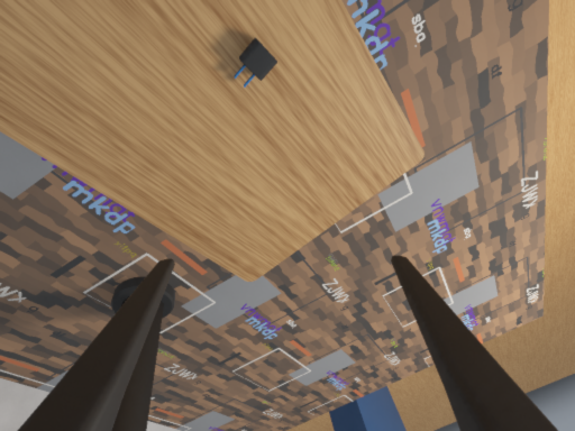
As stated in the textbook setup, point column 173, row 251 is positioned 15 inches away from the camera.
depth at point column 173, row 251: 15 inches
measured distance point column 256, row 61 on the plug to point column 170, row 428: 29.8 inches
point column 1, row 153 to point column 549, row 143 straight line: 56.3 inches
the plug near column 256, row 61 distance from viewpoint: 10.1 inches
